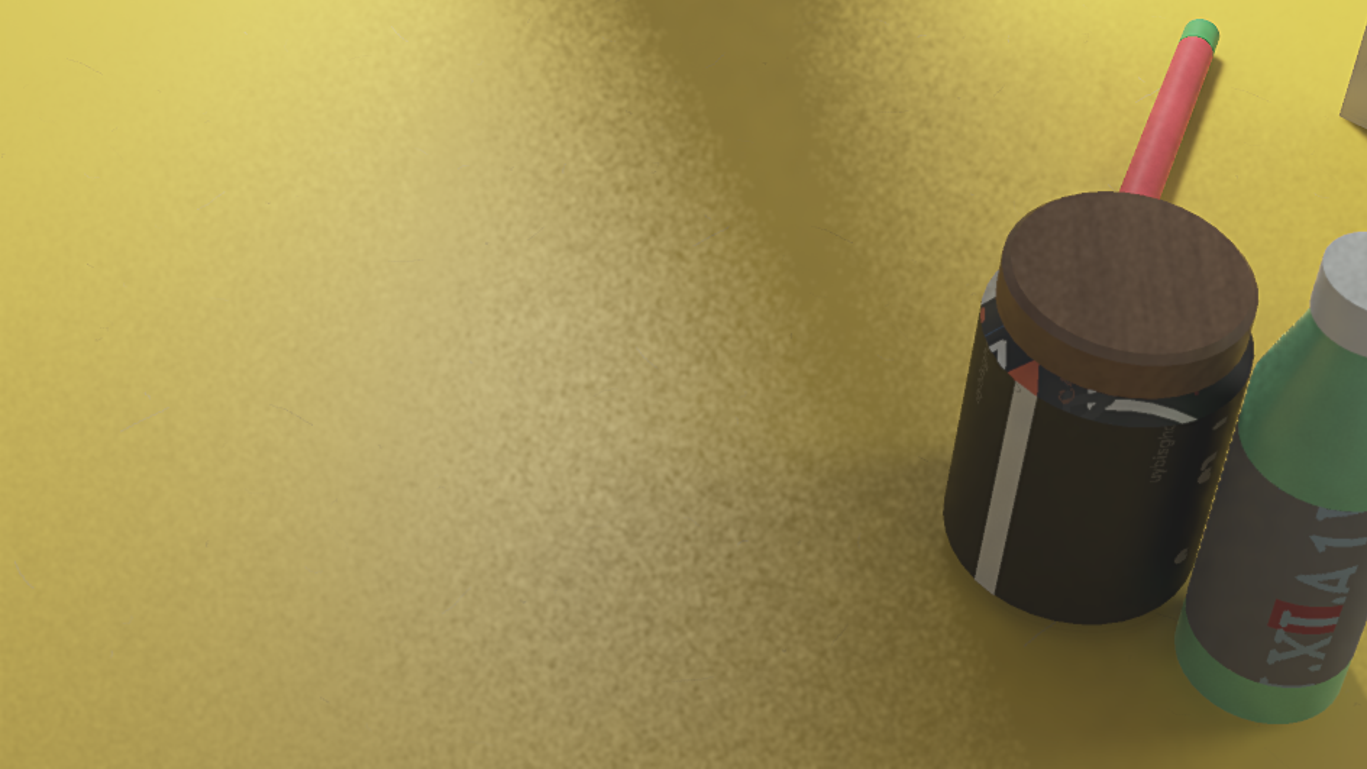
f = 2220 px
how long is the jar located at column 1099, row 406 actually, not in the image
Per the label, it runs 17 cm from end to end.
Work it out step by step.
Physical size = 17.0 cm (your figure)
So the length is 17.0 cm.
